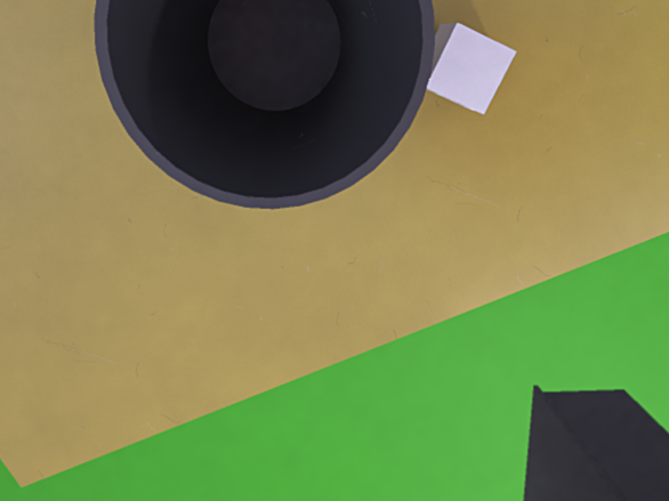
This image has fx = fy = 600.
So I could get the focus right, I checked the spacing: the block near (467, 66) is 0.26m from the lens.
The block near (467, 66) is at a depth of 0.26m.
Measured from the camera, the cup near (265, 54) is 0.275m away.
